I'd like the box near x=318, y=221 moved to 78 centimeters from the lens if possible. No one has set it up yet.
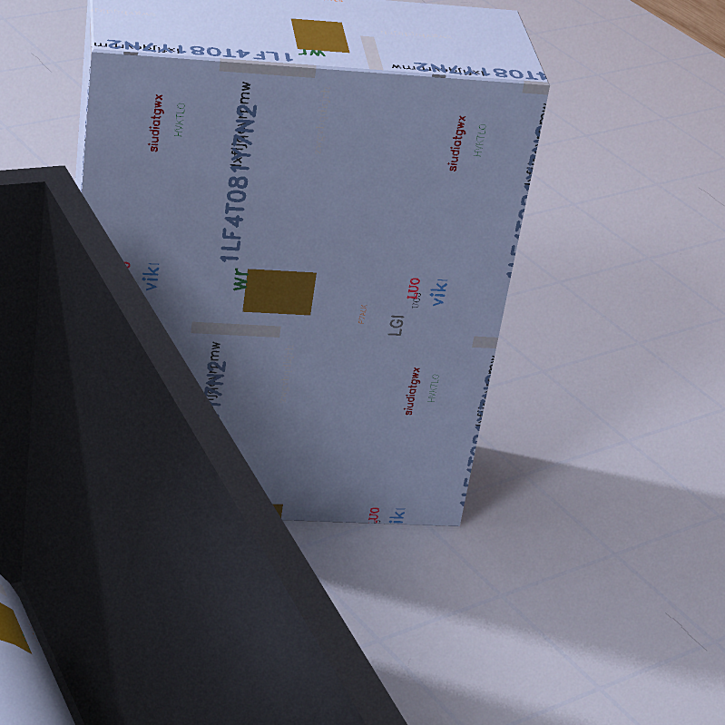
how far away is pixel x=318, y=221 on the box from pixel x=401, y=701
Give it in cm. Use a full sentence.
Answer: From pixel x=318, y=221 on the box to pixel x=401, y=701 it is 17.4 centimeters.
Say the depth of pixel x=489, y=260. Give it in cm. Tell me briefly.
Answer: The depth of pixel x=489, y=260 is 76.9 centimeters.
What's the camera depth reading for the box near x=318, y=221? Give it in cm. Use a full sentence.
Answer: The camera sees the box near x=318, y=221 at a depth of 75.1 centimeters.
